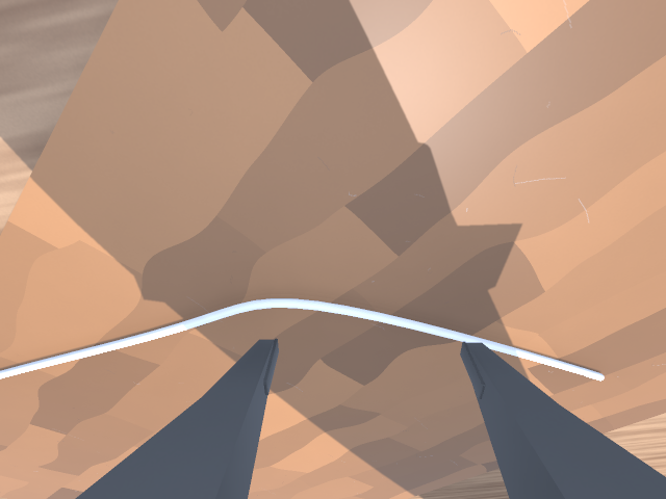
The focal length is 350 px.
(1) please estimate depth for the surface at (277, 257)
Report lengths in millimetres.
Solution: about 130 millimetres
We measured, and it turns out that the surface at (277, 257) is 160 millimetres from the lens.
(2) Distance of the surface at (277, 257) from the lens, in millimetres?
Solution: 160 millimetres
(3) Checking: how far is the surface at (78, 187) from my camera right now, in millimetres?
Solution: about 135 millimetres
